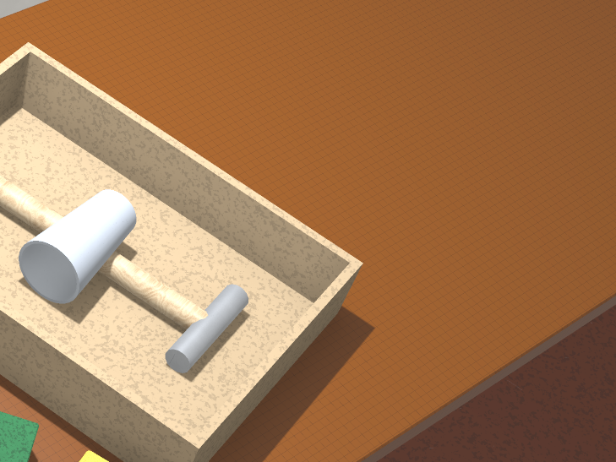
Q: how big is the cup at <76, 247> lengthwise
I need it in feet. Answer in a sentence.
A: It measures roughly 0.4 feet.
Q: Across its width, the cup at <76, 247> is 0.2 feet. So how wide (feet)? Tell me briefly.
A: 0.2 feet wide.
